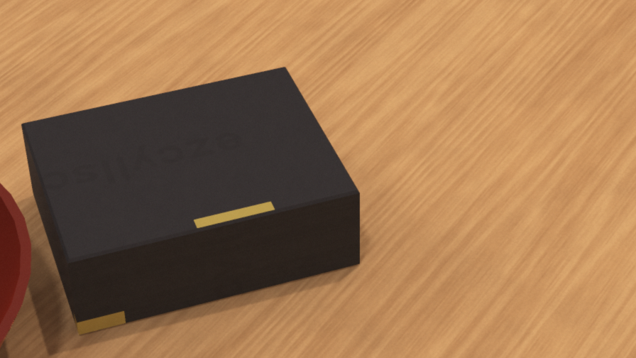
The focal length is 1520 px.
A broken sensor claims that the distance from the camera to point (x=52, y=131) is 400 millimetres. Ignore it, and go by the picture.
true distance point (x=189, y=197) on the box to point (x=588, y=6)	207 millimetres.
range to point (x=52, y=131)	477 millimetres.
